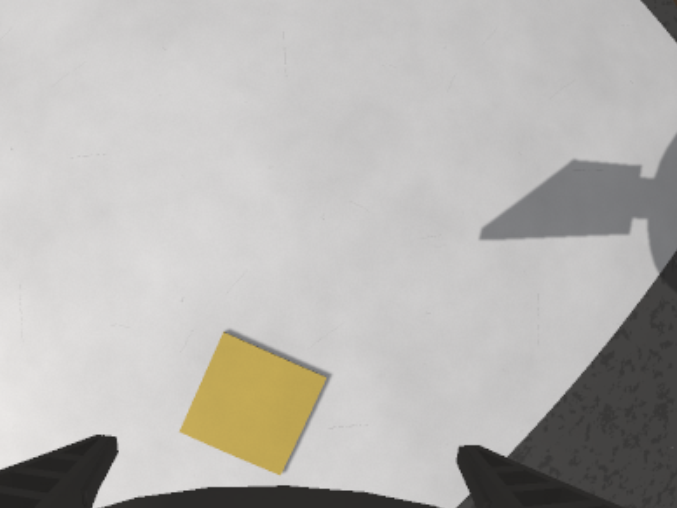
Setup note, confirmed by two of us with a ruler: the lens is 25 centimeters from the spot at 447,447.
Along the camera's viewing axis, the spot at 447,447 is 25 centimeters out.
